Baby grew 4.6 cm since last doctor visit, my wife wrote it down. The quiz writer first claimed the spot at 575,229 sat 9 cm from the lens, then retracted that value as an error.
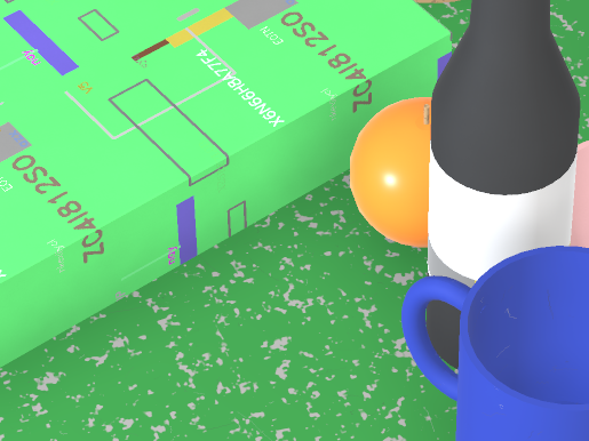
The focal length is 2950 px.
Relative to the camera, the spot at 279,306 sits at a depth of 130 cm.
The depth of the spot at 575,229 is 132 cm.
